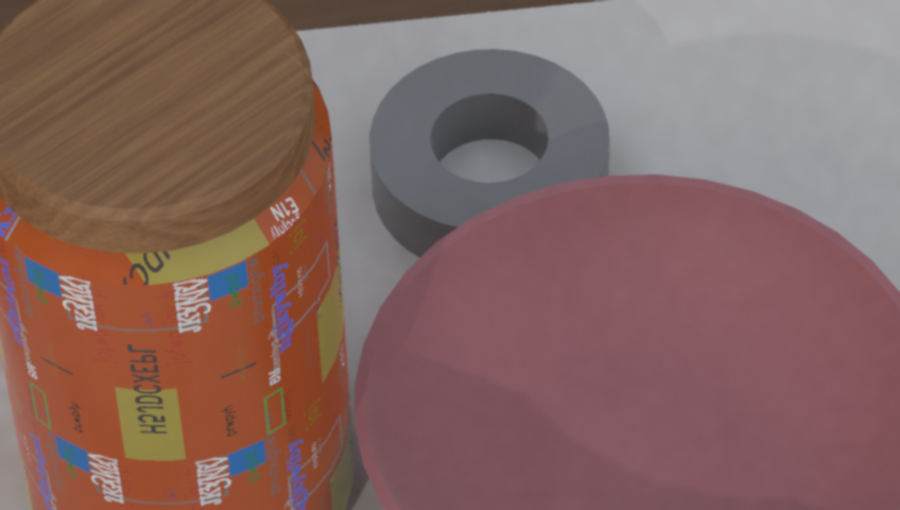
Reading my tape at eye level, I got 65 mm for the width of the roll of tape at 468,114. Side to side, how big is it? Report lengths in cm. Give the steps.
Real span ~ 6.5 cm (as stated)
So the width is 6.5 cm.
